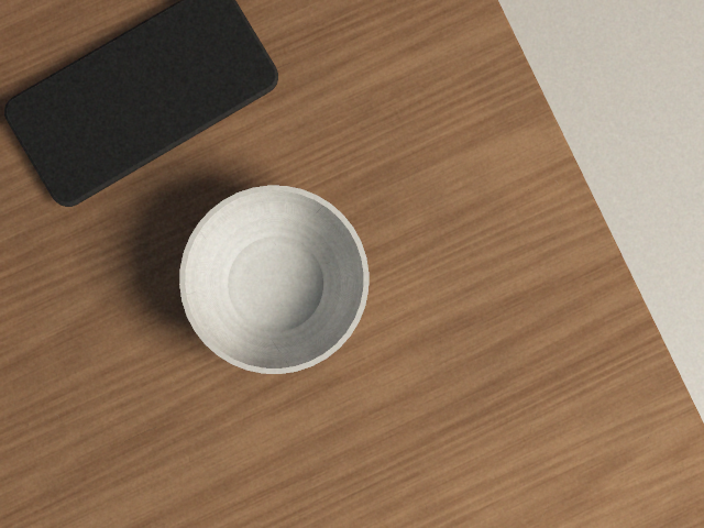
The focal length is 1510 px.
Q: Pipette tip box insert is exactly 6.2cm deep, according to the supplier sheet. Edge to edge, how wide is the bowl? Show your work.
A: Depth: about 82.8 cm
Endpoints: (207, 346), (340, 213)
Apparent span = sqrt((340 - 207)^2 + (346 - 213)^2) = 188 px
Actual span = depth * apparent span / focal length = 82.8 * 188 / 1510 = 10.3 cm
